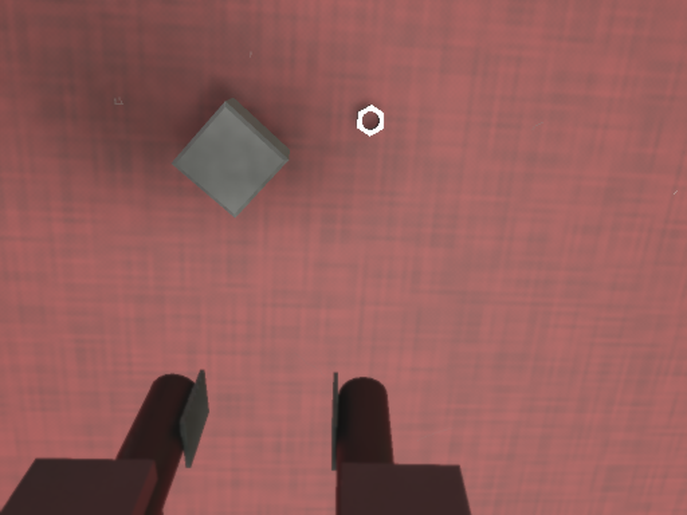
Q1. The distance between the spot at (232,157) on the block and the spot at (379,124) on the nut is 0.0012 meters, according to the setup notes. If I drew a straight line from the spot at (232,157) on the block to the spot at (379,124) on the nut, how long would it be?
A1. It looks closer to 0.058 meters, so I'd double-check that 0.0012 meters.

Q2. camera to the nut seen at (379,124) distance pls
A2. ~0.211 meters

